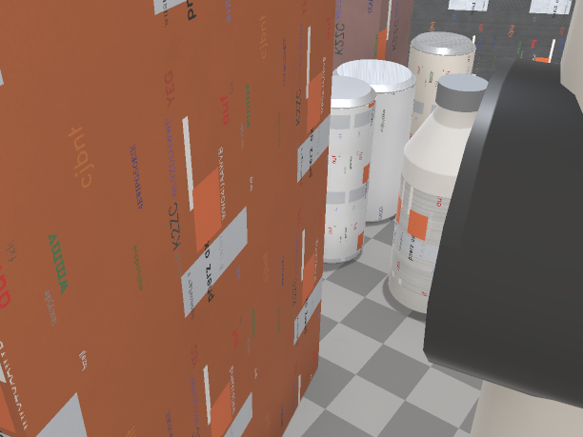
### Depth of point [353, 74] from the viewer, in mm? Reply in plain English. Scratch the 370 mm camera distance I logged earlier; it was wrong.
Point [353, 74] has a depth from the camera of 499 mm.

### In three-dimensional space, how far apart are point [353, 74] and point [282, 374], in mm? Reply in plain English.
Taking depth into account, point [353, 74] and point [282, 374] are 258 mm apart.

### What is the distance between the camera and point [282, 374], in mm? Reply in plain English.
Point [282, 374] sits 334 mm from the camera.

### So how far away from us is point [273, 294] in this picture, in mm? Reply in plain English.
The camera depth at point [273, 294] is 293 mm.

